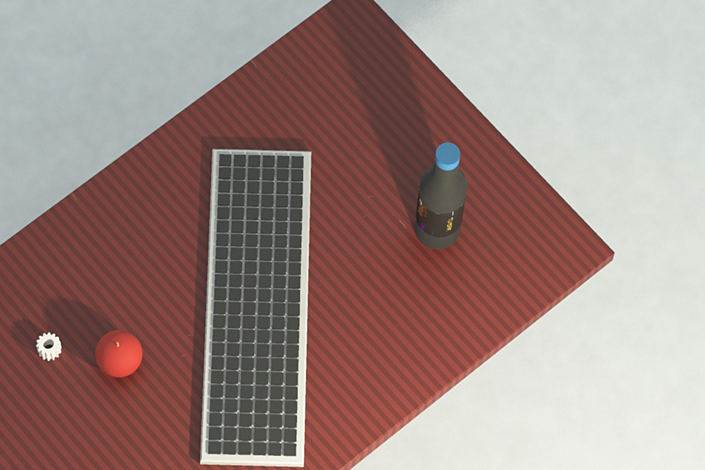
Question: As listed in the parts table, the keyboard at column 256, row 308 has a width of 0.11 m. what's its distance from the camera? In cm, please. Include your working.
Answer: True span = 11.0 cm (your figure)
Endpoints: (206, 306), (307, 309)
Apparent span = sqrt((307 - 206)**2 + (309 - 306)**2) = 101 px
Focal length ~ 2820 px
Distance from the camera = focal length * true span / apparent span = 2820 * 11.0 / 101 = 307.1 cm
